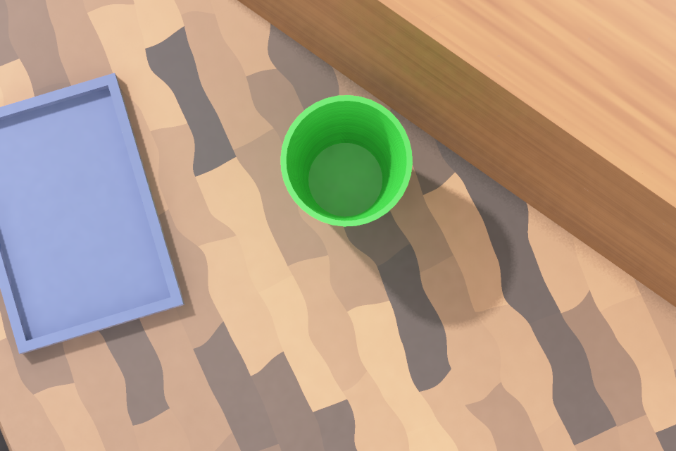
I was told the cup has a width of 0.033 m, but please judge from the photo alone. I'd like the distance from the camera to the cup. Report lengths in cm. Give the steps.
Actual size ≈ 6.9 cm
Edge pixels: (300, 114), (392, 207)
Size in pixels = √((392 − 300)² + (207 − 114)²) = 131 px
Focal length ≈ 1960 px
Depth = focal length × actual size ÷ size in pixels = 1960 × 6.9 ÷ 131 = 103.2 cm
